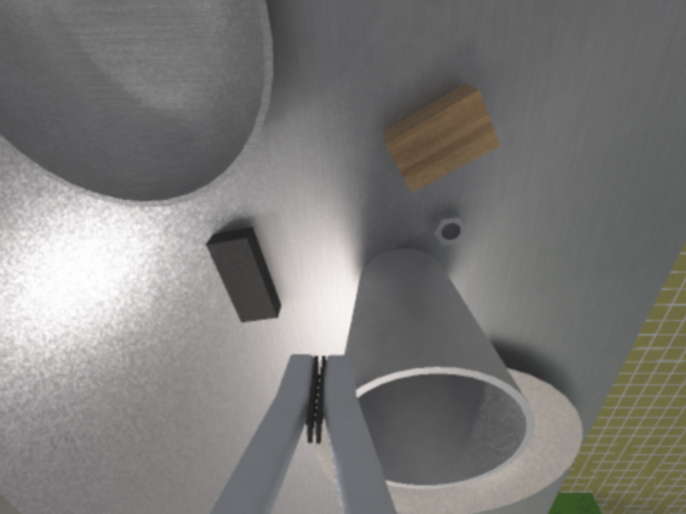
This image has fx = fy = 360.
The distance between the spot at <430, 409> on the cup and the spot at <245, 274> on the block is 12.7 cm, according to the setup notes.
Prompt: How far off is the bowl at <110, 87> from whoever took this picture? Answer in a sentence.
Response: It's 17.1 cm away.

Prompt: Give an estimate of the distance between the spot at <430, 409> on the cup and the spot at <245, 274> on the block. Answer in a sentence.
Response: The answer is 12.7 cm.

